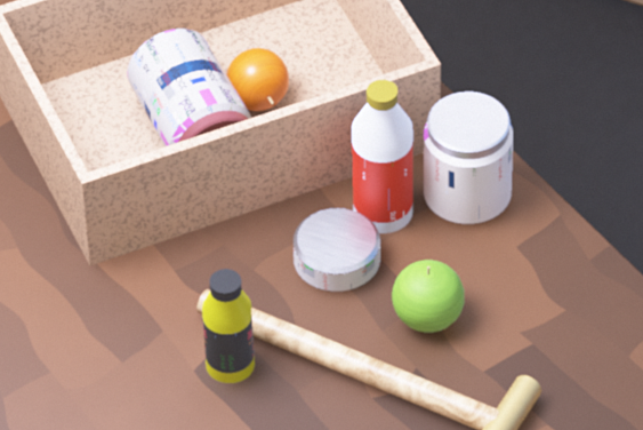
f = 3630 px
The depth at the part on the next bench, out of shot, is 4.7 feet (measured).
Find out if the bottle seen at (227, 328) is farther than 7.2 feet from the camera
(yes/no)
yes
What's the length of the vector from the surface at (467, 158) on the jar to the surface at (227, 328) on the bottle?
1 foot
